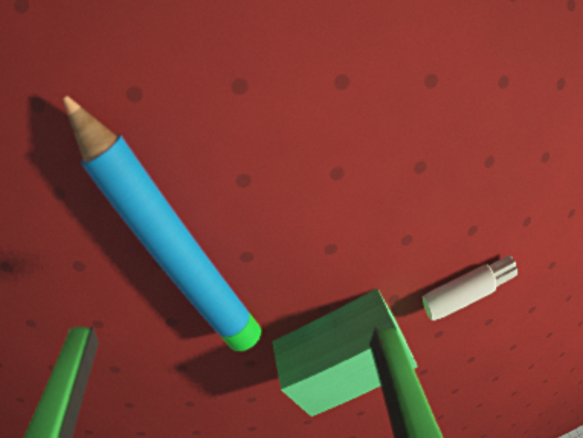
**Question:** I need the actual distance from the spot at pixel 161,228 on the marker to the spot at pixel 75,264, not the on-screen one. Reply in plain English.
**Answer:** 5.5 centimeters or so.

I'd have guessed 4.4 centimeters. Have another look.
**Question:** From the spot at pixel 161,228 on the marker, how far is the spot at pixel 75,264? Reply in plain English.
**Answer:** Around 5.5 centimeters, point to point.

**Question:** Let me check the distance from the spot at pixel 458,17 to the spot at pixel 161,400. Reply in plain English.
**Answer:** It comes to 25.2 centimeters.

